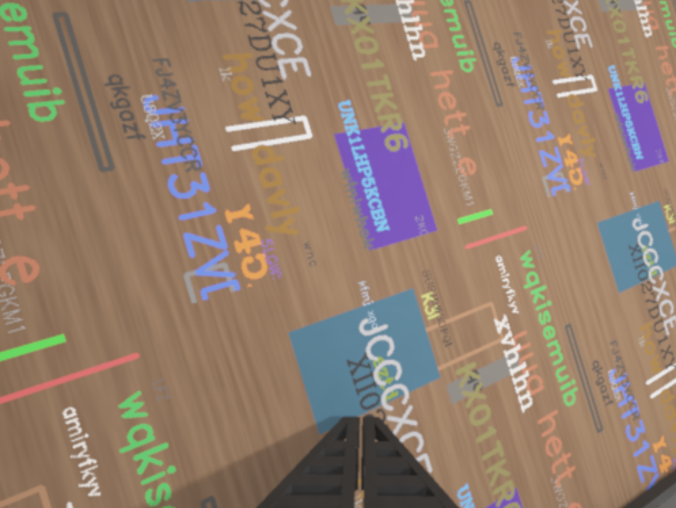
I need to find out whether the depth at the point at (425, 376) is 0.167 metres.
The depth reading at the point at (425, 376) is 0.135 metres.
